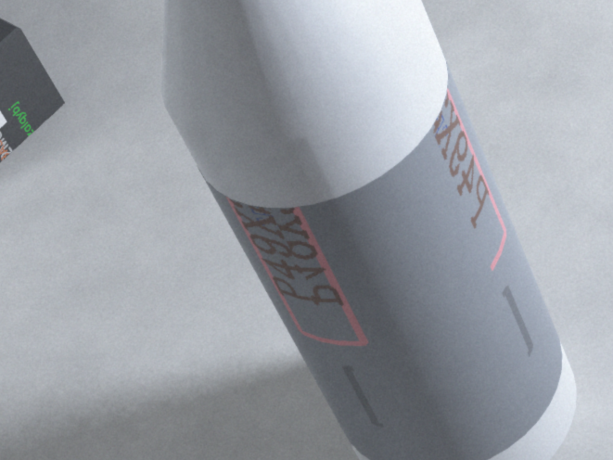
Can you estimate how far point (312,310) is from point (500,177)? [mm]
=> 138 mm
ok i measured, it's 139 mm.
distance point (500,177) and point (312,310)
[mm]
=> 139 mm
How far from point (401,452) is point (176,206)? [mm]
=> 156 mm
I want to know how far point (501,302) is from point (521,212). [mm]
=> 102 mm
